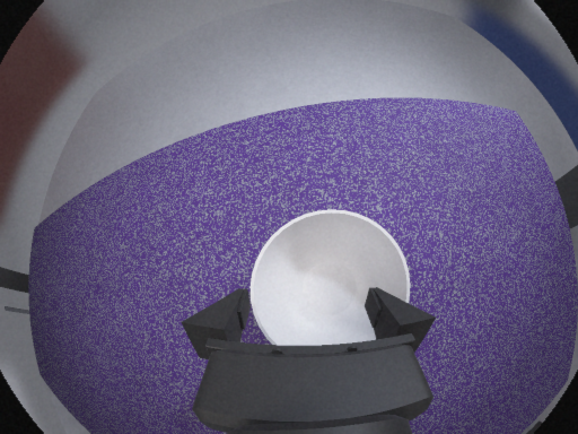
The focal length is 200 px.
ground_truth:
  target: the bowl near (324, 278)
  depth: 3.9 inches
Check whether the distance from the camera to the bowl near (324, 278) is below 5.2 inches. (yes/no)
yes
